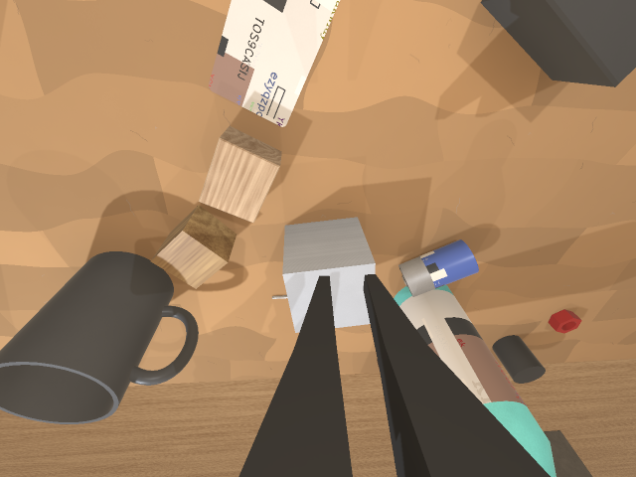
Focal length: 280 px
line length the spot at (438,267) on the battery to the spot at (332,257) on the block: 108 millimetres.
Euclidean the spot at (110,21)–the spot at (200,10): 51 millimetres.
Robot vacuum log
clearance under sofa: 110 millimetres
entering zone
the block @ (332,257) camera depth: 197 millimetres.
